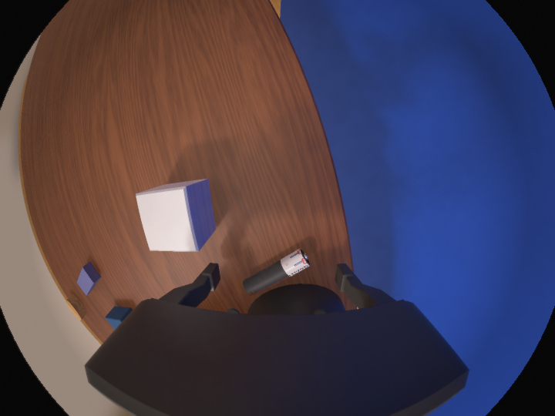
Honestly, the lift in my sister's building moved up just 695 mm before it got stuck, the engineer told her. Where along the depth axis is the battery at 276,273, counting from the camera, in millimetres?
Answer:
120 mm
